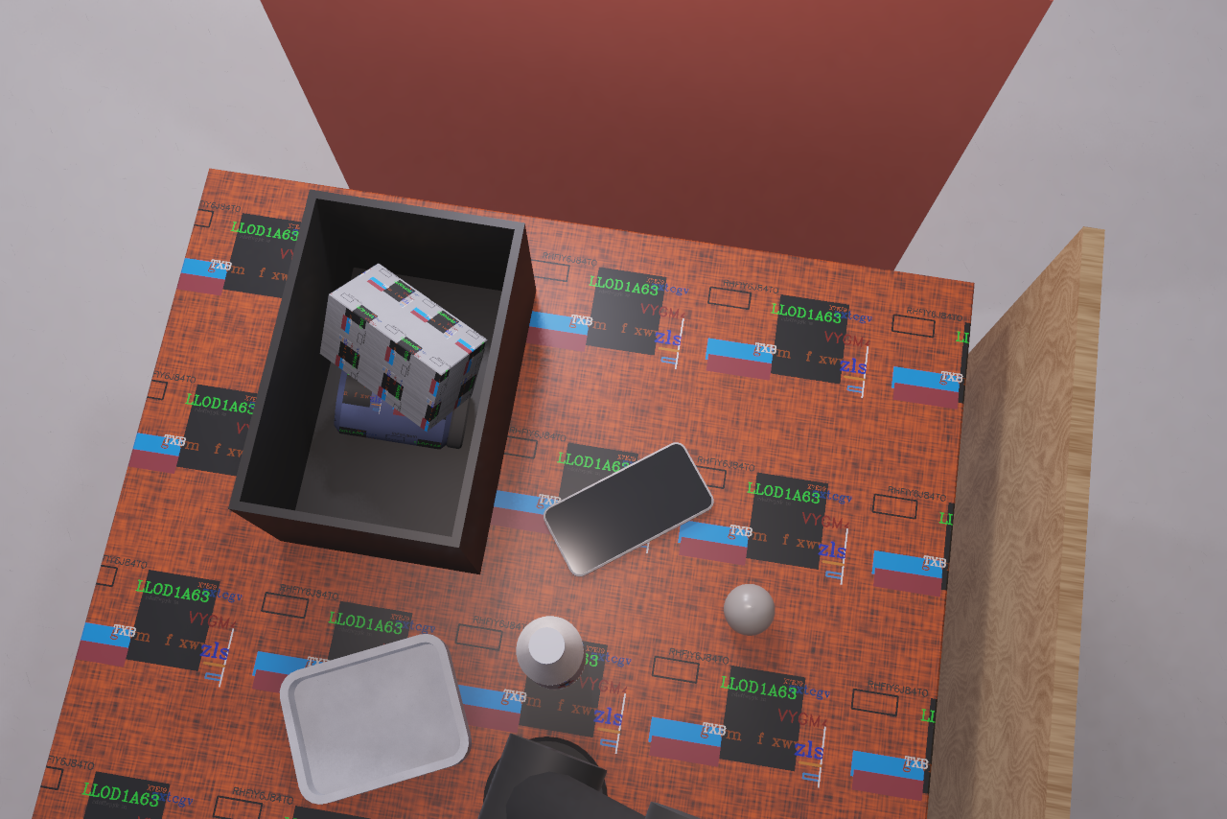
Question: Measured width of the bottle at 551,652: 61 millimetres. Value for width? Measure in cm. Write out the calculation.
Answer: Actual size ≈ 6.1 cm (as stated)
There's nothing to calculate: the width is 6.1 cm.
